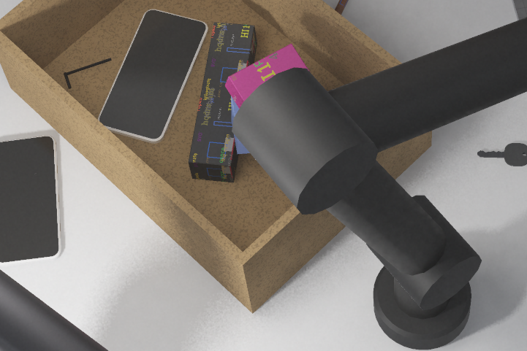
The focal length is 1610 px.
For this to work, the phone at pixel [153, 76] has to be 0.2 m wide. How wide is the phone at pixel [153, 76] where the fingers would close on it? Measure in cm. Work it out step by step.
Distance ~ 173.4 cm
Endpoints: (122, 62), (184, 88)
Size in the image = sqrt((184 - 122)**2 + (88 - 62)**2) = 67 px
Real size = distance * size in the image / focal length = 173.4 * 67 / 1610 = 7.2 cm
